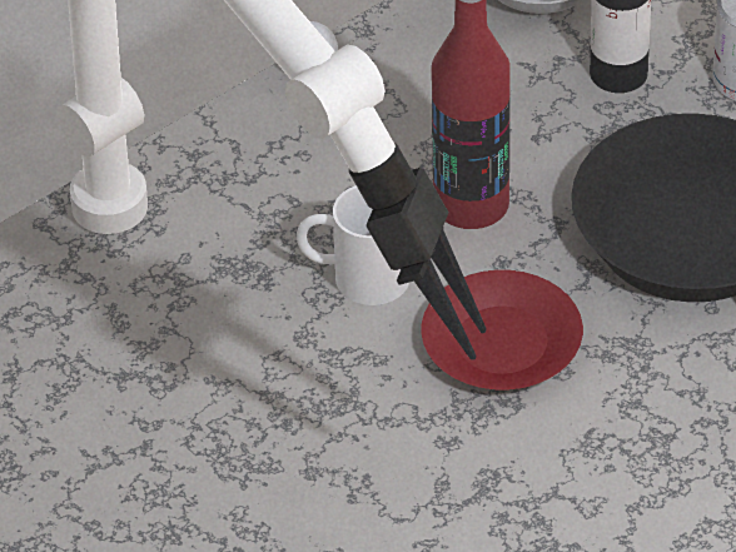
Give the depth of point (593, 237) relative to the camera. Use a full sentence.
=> The distance from the camera to point (593, 237) is 3.85 metres.
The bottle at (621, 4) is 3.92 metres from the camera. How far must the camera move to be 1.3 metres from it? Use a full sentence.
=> That comes to 2.62 metres.
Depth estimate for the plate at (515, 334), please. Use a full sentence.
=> The plate at (515, 334) sits 3.78 metres from the camera.
